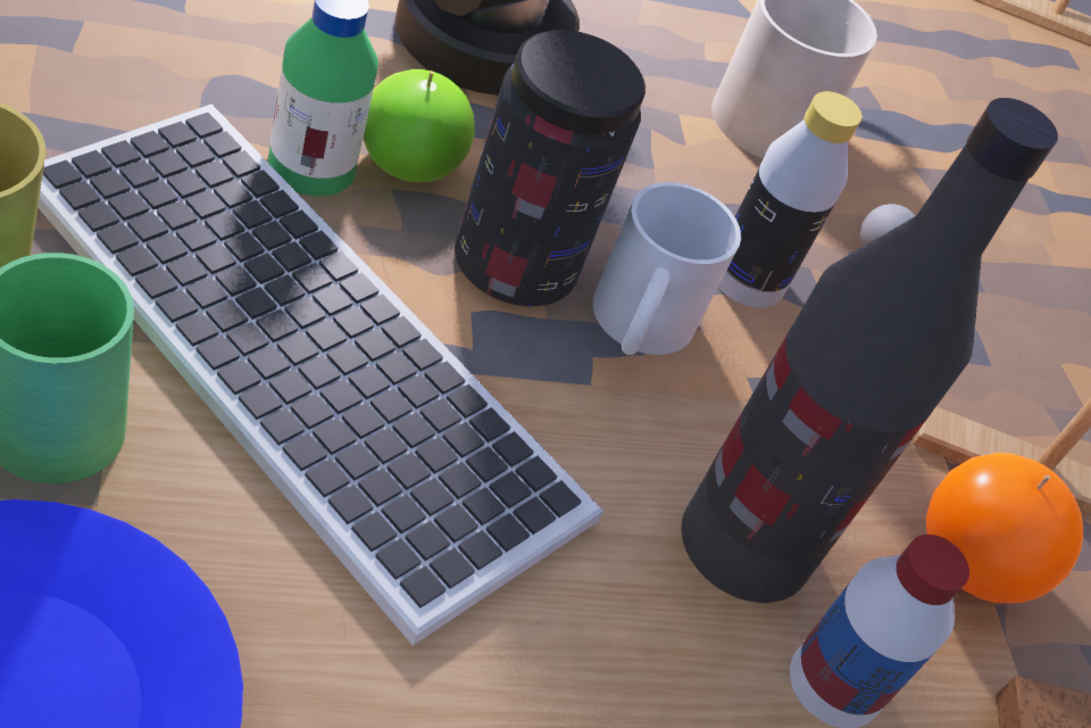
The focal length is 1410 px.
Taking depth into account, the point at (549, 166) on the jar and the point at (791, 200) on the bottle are 16 cm apart.
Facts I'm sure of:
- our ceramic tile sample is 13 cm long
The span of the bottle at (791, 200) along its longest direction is 15 cm.
